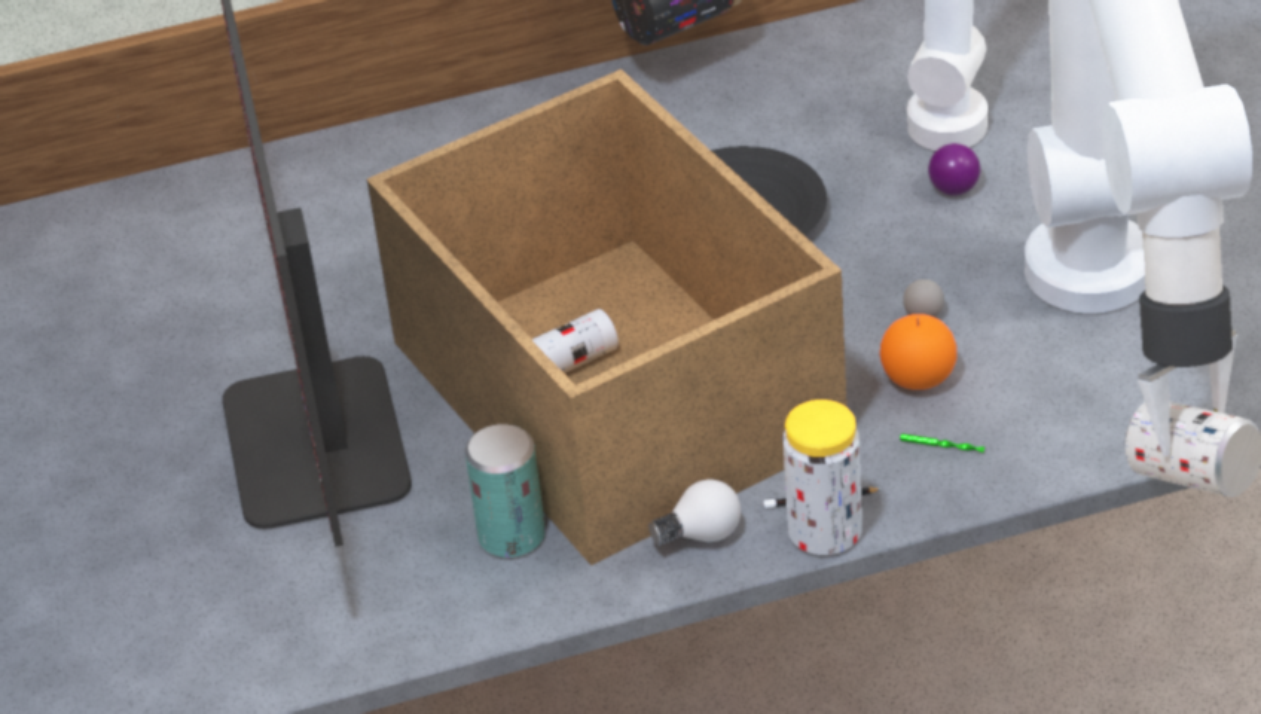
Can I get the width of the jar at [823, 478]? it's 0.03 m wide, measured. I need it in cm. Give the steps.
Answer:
Actual span = 3.0 cm (from the question)
No estimate is needed, so the answer is 3.0 cm.
